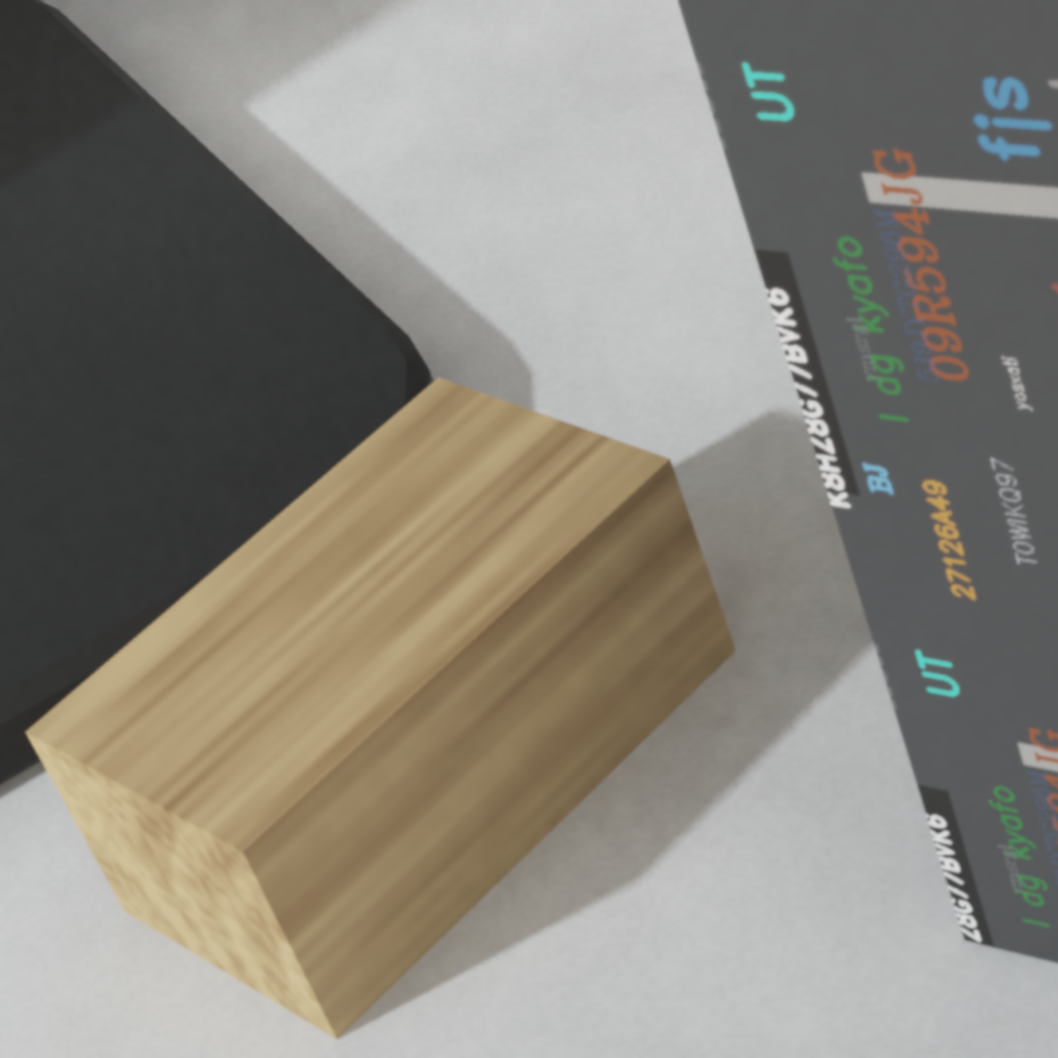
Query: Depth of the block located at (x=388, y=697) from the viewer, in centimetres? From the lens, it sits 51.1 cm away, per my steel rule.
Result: 51.1 cm.
